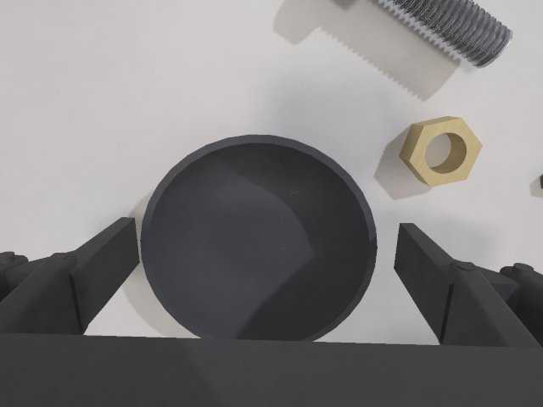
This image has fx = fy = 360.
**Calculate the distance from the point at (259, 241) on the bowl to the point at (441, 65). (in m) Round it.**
Approx. 0.11 m

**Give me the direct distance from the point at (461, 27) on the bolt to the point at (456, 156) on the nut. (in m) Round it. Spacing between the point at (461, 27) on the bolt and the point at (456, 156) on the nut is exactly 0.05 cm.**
0.05 cm can't be right. It looks like about 0.05 m.

